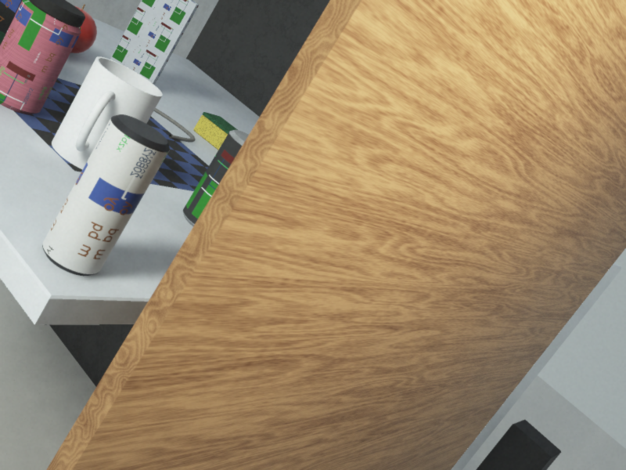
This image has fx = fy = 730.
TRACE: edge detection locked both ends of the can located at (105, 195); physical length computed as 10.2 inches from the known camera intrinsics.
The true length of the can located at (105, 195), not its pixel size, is 10.2 inches.
